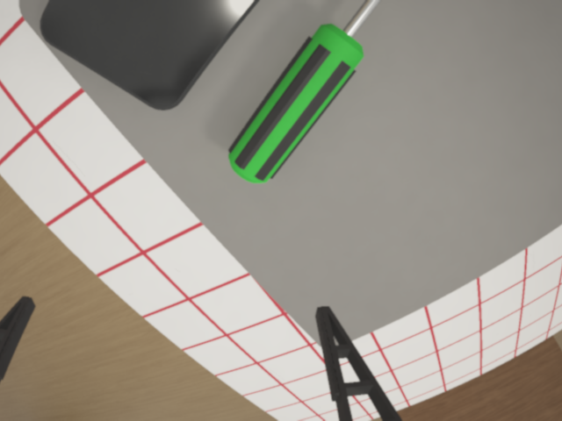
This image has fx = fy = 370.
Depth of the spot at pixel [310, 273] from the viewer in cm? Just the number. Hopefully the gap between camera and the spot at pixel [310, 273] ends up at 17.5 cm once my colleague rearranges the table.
23.1
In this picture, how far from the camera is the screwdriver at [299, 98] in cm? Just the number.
14.3
